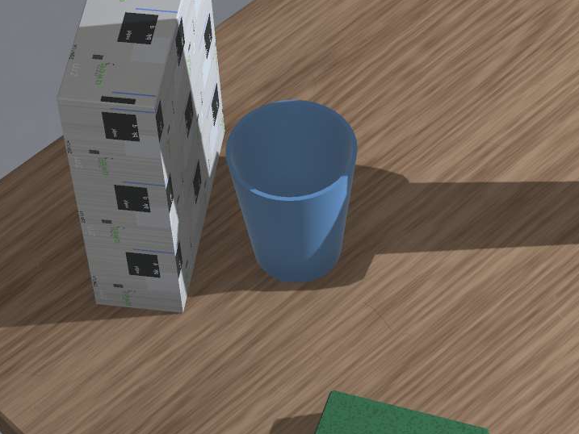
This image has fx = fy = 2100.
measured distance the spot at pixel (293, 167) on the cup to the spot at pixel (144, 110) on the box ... 0.2 m
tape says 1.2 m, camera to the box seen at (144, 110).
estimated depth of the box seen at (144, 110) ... 1.2 m
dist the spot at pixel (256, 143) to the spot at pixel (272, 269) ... 0.08 m
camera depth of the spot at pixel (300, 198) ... 1.28 m
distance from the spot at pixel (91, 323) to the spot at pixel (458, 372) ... 0.24 m
